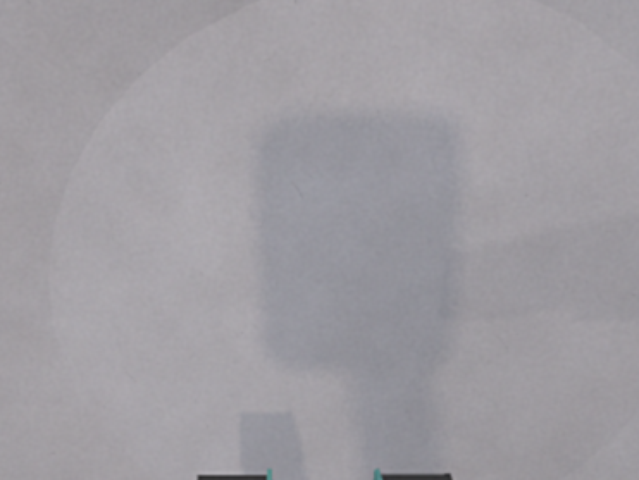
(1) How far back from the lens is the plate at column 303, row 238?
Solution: approx. 6.3 inches
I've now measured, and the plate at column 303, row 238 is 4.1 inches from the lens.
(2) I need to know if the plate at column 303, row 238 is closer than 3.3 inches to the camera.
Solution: no
